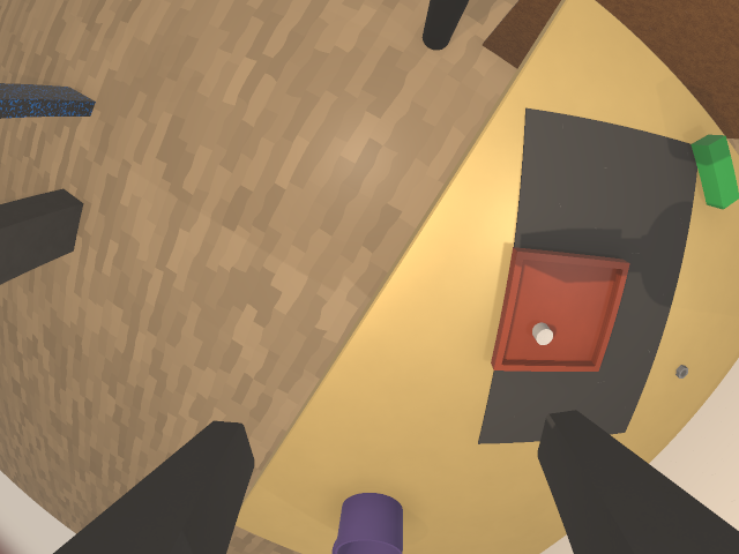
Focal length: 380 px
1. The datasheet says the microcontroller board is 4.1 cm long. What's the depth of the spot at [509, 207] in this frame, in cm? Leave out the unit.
32.8
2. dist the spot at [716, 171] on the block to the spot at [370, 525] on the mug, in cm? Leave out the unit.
56.6
